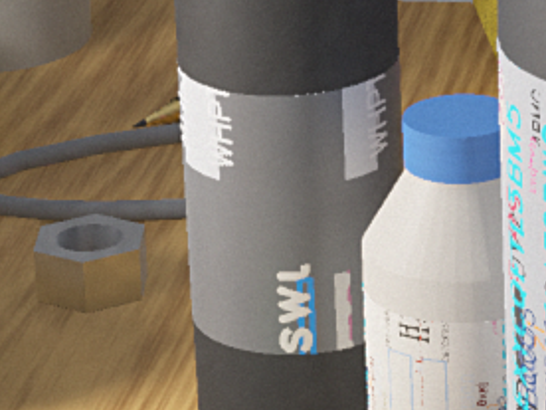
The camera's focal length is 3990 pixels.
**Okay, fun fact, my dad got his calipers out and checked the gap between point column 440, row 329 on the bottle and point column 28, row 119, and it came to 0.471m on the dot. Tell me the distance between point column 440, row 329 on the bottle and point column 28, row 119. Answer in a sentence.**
In the real scene, point column 440, row 329 on the bottle and point column 28, row 119 are separated by 0.471m, point to point.

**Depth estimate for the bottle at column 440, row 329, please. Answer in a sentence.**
The camera sees the bottle at column 440, row 329 at a depth of 1.359m.

